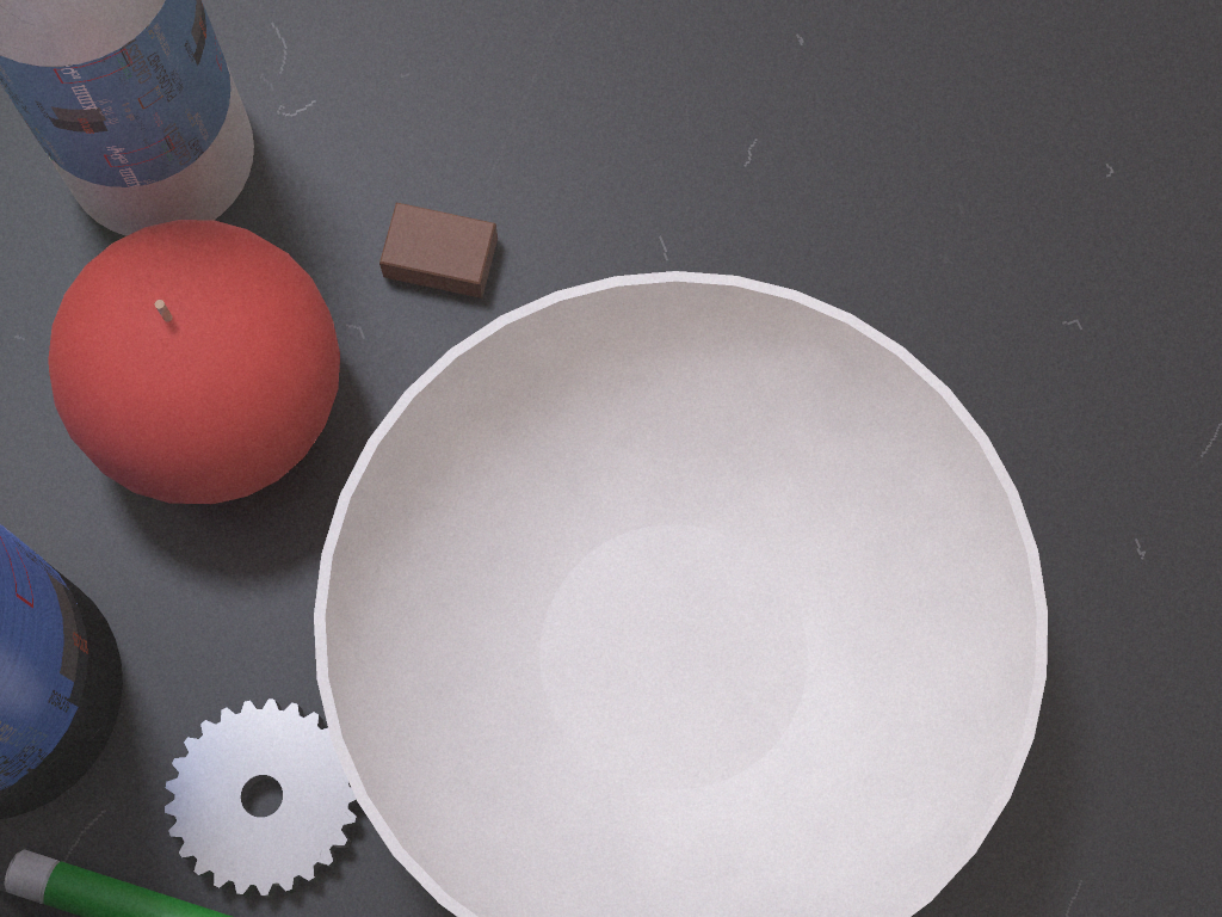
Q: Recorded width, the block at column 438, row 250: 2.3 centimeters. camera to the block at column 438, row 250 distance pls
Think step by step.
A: True size ≈ 2.3 cm, as given
Edge pixels: (430, 287), (446, 212)
Size in the image = sqrt((446 - 430)^2 + (287 - 212)^2) = 77 px
Focal length ≈ 1940 px
Depth = focal length * true size / size in the image = 1940 * 2.3 / 77 = 57.9 cm
